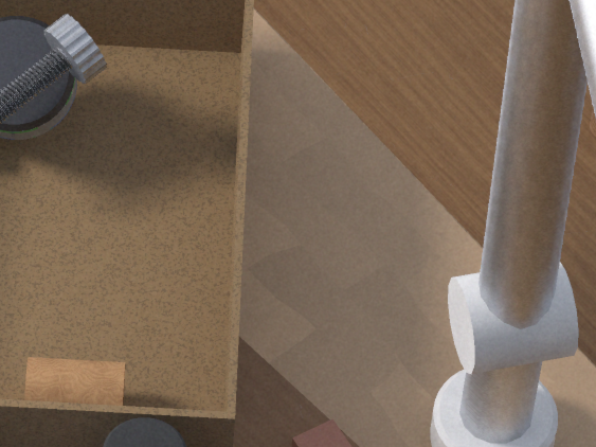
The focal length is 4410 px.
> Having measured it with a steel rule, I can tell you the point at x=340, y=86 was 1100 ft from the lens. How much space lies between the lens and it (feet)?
About 13.2 ft, going by the photo. Is 1100 ft a typo?
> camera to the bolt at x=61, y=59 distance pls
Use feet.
approximately 10.2 ft
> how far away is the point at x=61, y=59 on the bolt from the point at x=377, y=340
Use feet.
approximately 1 ft
